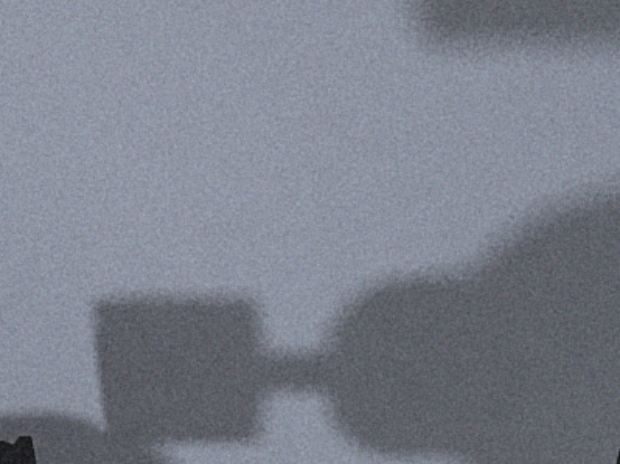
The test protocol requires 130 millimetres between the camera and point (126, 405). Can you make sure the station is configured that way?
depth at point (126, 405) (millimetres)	132
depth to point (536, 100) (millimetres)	111
